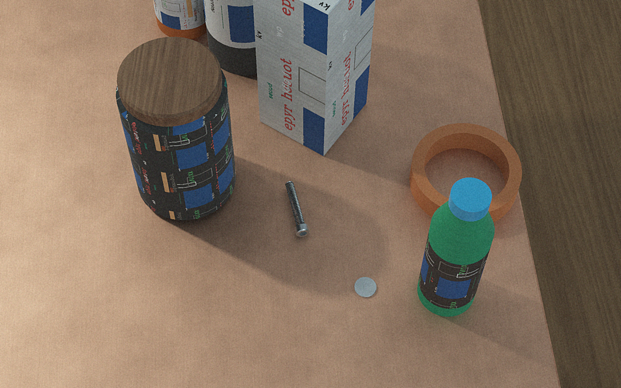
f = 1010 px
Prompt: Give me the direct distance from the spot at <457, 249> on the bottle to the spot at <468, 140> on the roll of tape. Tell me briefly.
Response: Around 20 cm.

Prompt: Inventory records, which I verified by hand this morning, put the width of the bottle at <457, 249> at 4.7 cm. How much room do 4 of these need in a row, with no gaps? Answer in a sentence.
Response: That comes to 18.8 cm.

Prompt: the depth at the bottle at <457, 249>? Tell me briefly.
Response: 75.4 cm from the camera.

